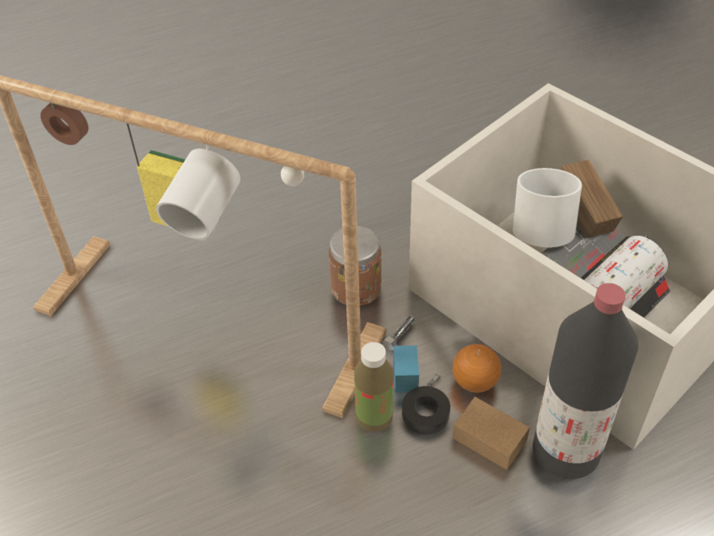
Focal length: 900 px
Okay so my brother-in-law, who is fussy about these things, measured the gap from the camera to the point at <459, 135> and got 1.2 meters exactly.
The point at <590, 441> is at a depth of 0.804 meters.
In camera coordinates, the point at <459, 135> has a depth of 1.2 meters.
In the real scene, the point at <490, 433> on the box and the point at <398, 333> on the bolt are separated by 0.158 meters, point to point.
